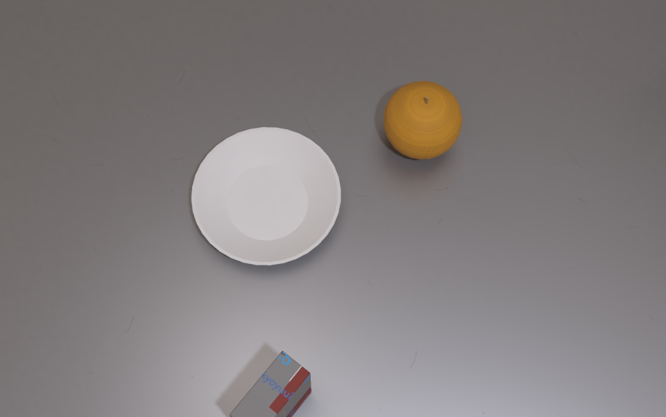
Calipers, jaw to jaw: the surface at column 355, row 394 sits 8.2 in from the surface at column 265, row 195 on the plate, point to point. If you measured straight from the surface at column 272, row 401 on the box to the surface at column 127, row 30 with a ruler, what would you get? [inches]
17.4 in
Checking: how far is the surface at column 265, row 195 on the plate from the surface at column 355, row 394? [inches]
8.2 in
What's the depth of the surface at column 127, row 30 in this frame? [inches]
38.7 in
